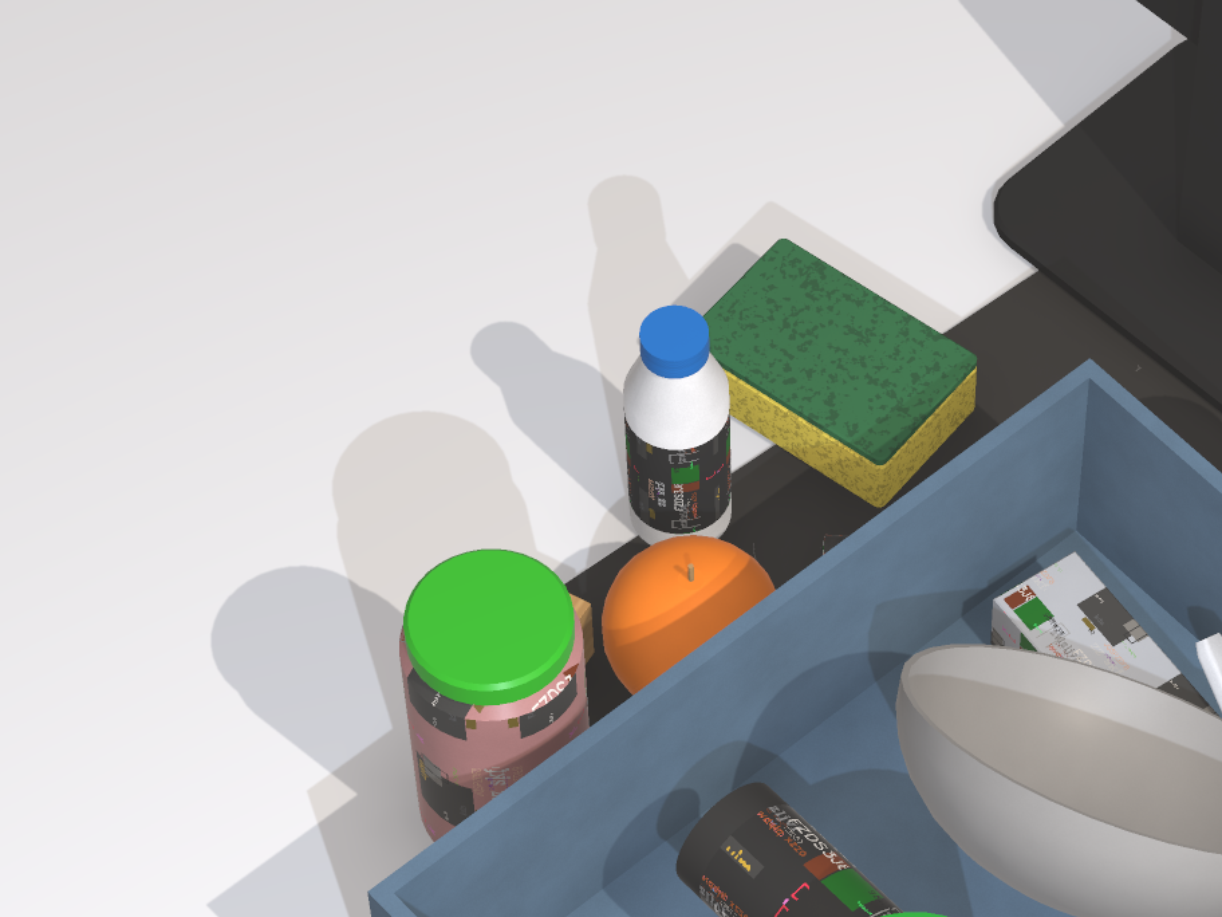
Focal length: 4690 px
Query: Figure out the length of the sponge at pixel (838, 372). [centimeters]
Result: I'd put the sponge at pixel (838, 372) at 12 cm.
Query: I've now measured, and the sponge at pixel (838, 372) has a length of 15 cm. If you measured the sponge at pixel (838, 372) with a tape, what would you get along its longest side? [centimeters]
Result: Using the given value, 15 cm.
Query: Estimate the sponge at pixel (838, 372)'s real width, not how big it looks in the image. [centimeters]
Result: 10 cm
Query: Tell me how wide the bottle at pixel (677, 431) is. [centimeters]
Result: 6 cm
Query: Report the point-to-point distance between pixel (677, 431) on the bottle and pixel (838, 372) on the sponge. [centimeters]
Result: I get 14 cm.
